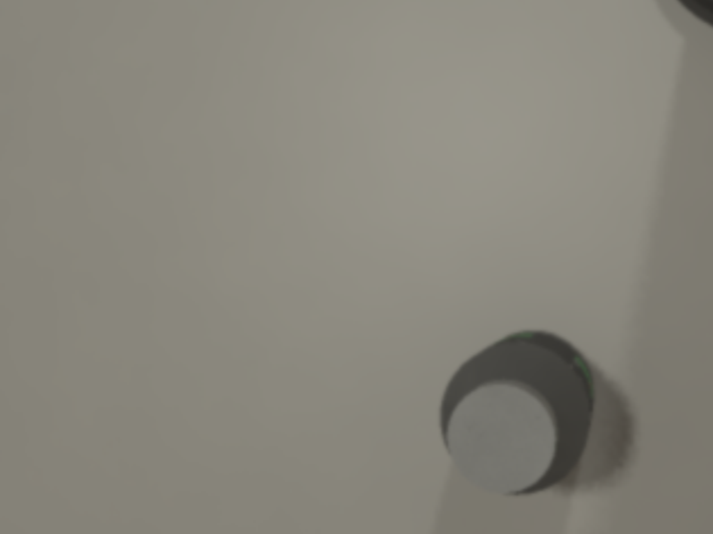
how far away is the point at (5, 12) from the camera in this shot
44.1 cm
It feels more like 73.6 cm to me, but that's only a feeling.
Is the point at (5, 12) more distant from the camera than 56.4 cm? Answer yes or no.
No
